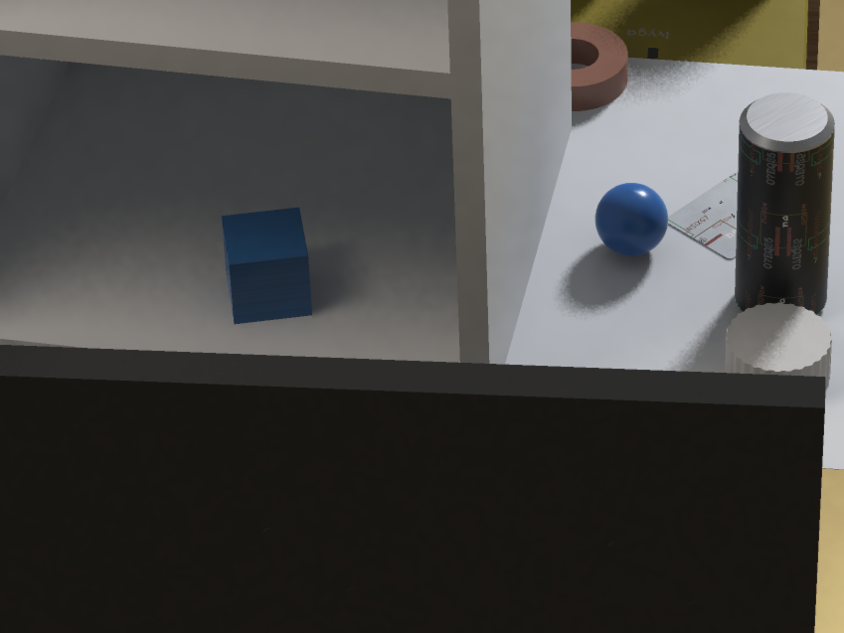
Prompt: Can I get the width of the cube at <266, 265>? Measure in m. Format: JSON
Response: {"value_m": 0.05}

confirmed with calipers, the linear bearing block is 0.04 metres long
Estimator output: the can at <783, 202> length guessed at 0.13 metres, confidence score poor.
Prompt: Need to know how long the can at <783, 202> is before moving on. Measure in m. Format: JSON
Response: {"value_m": 0.12}

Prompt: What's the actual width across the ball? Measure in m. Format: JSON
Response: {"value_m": 0.04}

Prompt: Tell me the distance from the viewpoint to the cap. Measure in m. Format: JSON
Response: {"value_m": 2.06}

